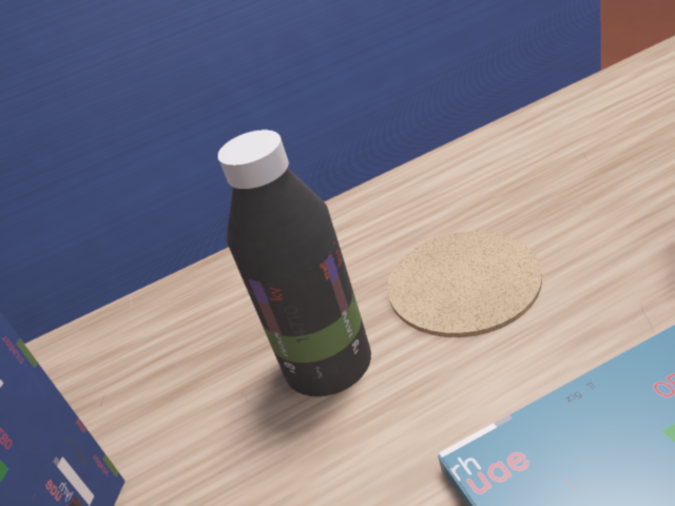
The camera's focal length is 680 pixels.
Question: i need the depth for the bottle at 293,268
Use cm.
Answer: Around 32.5 cm.

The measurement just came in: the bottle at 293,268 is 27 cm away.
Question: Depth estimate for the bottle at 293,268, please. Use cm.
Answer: 27 cm.

